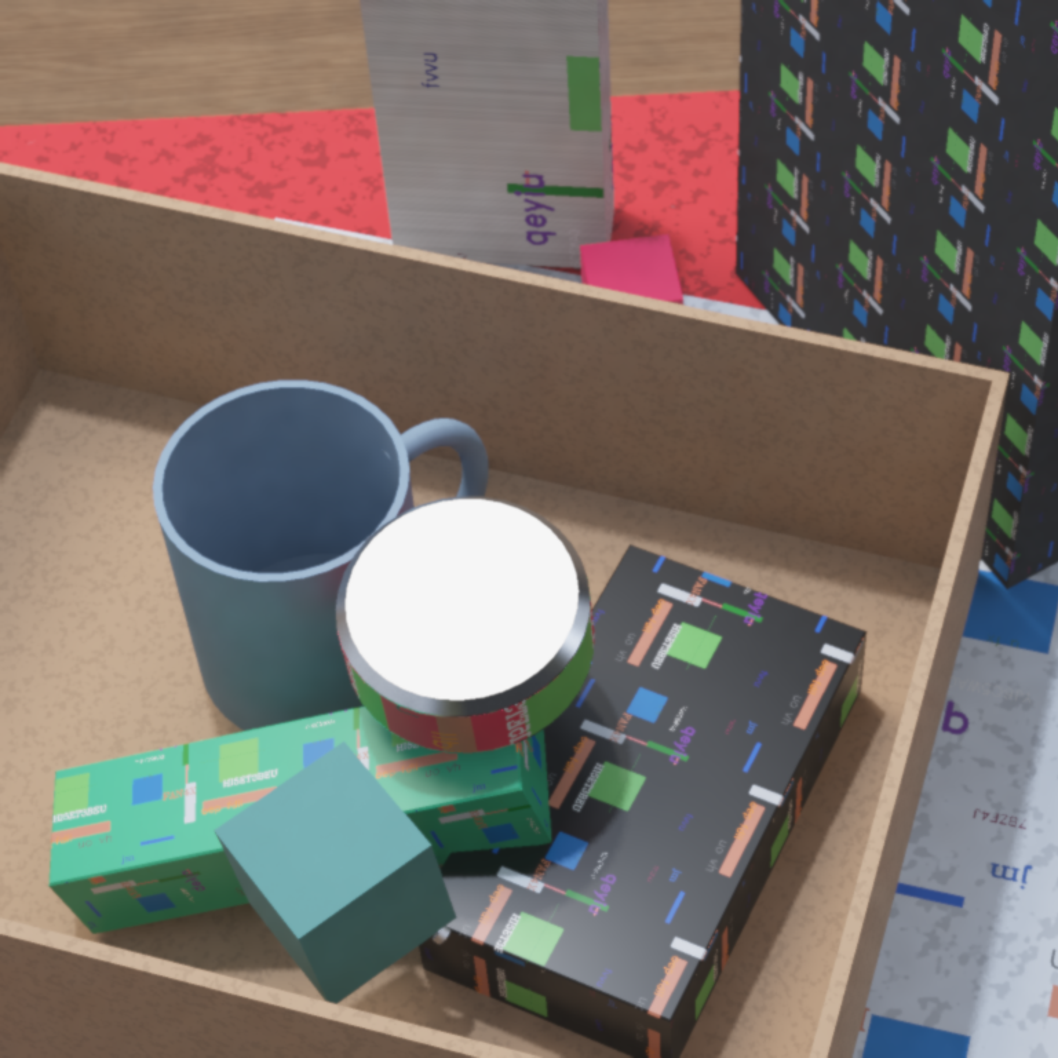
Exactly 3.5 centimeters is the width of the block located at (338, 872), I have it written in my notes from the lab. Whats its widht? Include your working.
Actual span ≈ 3.5 cm (your figure)
No estimate is needed, so the answer is 3.5 cm.
